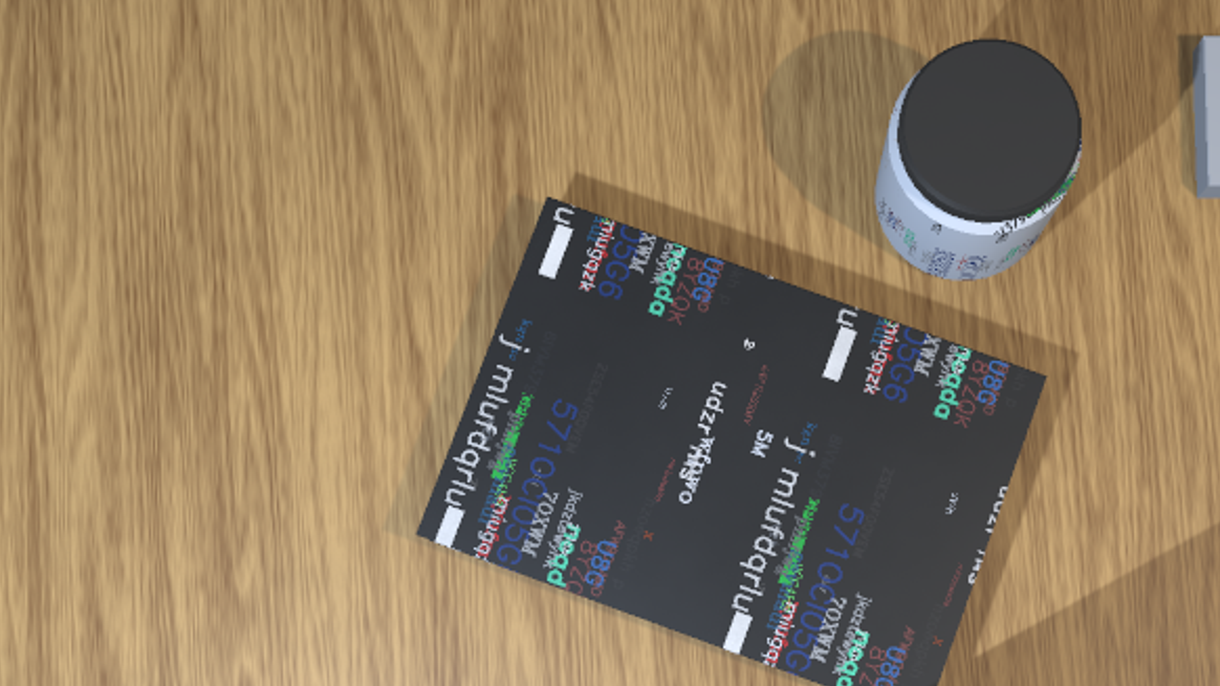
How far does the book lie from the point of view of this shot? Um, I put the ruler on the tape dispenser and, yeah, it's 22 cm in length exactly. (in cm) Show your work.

Actual size ~ 24.5 cm
Edges: (483, 366), (983, 548)
Size in the image = sqrt((983 - 483)**2 + (548 - 366)**2) = 532 px
Focal length ~ 1740 px
Depth = focal length * actual size / size in the image = 1740 * 24.5 / 532 = 80.1 cm
